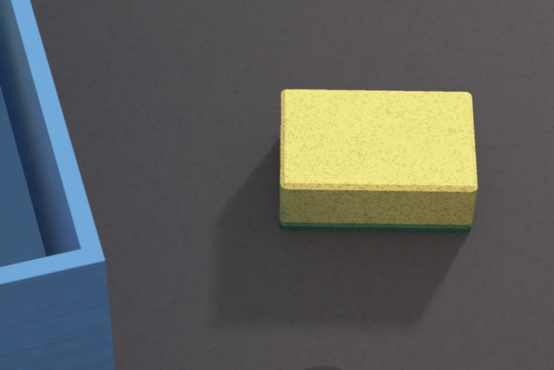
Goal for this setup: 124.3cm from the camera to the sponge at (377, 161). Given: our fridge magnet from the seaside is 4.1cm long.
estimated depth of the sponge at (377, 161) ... 94cm
